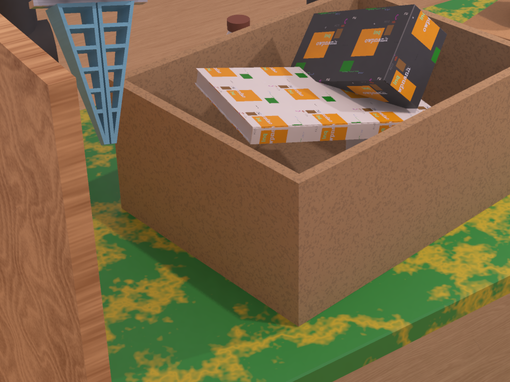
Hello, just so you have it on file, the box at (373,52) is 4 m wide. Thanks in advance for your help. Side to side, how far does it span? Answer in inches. I think there's been a mix-up: it looks like 4 inches, not 4 m.
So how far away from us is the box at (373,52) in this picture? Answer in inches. I'd say 46.2 inches.
